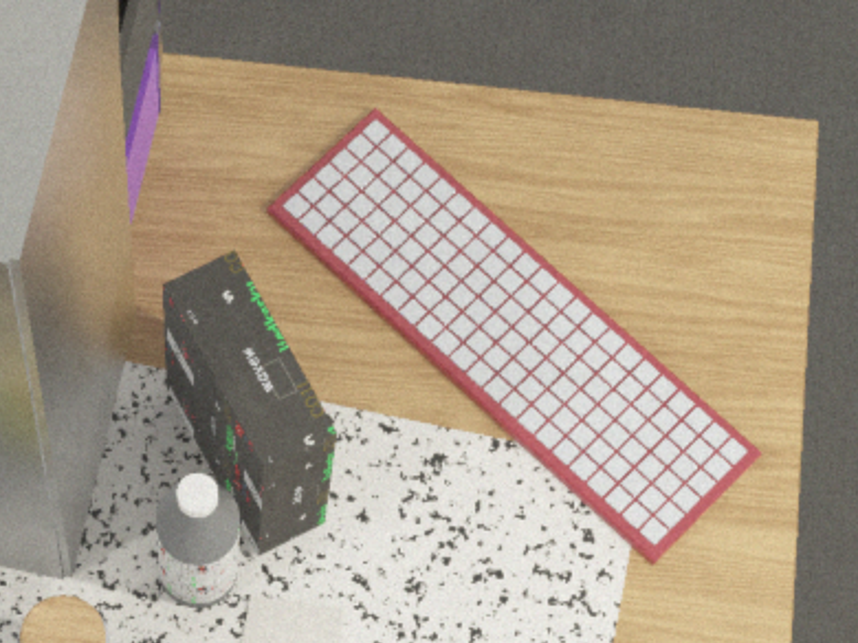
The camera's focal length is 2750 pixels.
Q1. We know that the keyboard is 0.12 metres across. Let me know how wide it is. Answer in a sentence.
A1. It's 0.12 metres.

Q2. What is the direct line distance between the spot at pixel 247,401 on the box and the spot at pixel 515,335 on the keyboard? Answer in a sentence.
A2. It comes to 0.31 metres.

